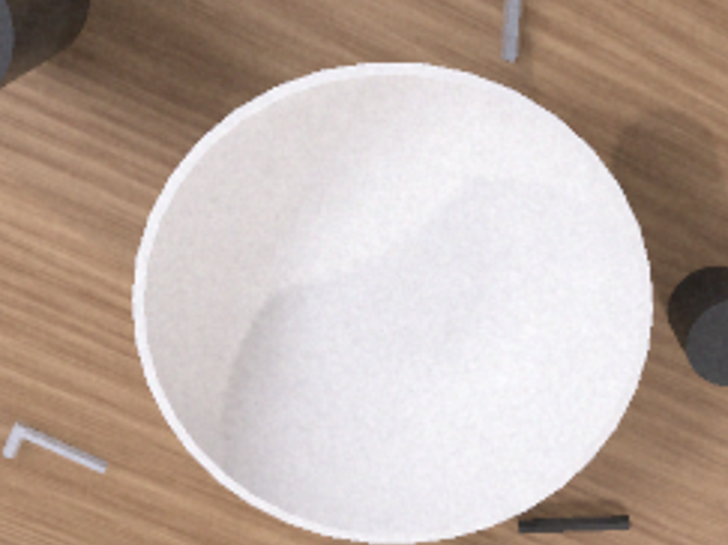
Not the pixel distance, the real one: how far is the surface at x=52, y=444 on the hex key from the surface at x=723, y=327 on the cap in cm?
Looks like 21.7 cm.

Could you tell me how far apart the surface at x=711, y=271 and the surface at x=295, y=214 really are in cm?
Close to 12.8 cm.

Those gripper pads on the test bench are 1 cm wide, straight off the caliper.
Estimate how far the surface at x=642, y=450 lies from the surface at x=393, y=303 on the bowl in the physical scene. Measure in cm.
It's about 9.9 cm.

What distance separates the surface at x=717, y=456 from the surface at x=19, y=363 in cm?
23.2 cm

